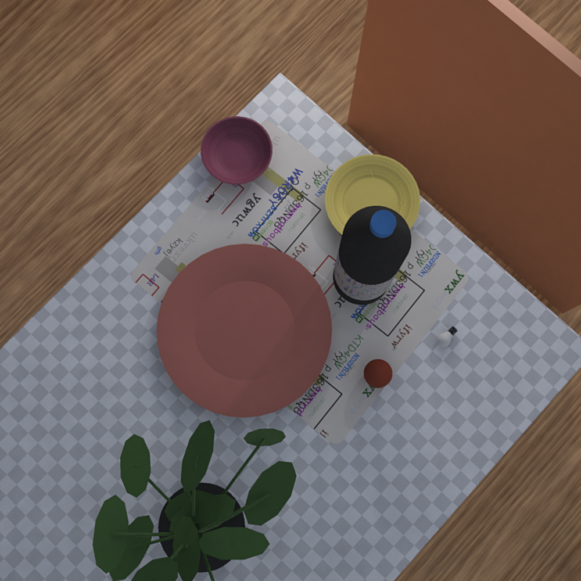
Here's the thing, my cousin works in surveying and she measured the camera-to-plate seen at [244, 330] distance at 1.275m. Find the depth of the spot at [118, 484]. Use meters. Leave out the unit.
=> 1.236
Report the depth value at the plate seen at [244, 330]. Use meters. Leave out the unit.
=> 1.275
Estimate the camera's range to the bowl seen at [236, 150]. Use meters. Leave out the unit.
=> 1.33
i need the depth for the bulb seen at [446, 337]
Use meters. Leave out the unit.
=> 1.258
